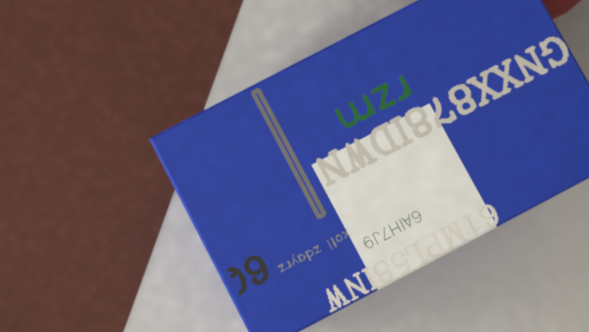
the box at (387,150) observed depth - 260 millimeters
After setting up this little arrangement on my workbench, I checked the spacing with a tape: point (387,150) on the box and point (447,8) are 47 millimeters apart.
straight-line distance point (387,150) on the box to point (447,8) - 47 millimeters
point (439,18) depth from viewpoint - 269 millimeters
